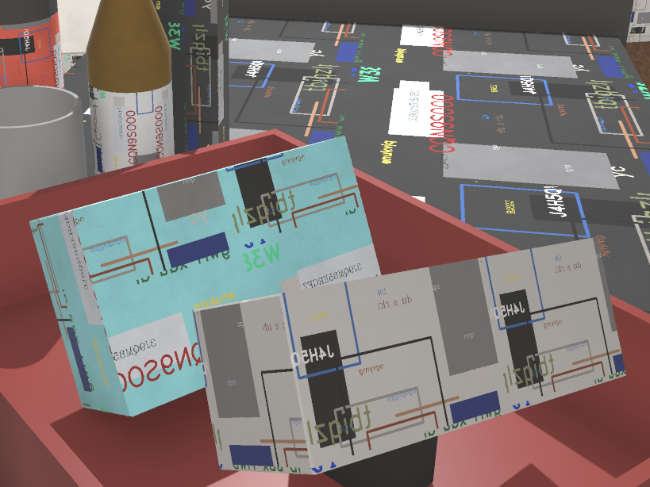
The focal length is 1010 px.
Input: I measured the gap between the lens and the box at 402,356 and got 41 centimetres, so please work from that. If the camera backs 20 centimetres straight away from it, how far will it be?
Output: 61 centimetres
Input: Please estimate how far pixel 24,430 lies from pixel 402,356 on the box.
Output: 16.9 centimetres
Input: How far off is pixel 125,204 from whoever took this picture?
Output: 51.3 centimetres
